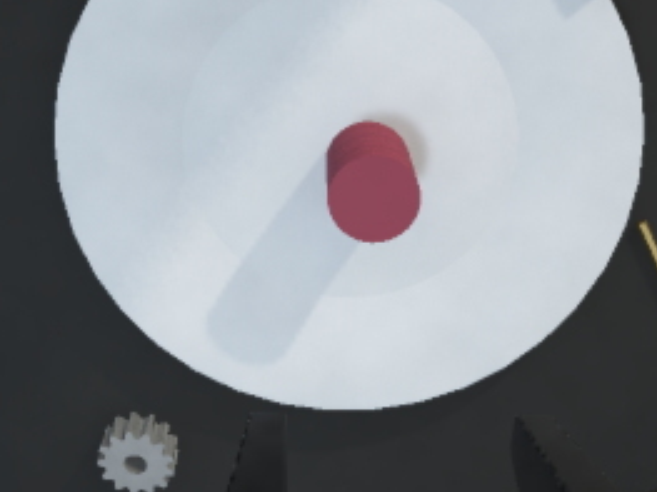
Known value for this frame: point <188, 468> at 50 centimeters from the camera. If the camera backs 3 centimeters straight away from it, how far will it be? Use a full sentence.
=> That comes to 53 centimeters.
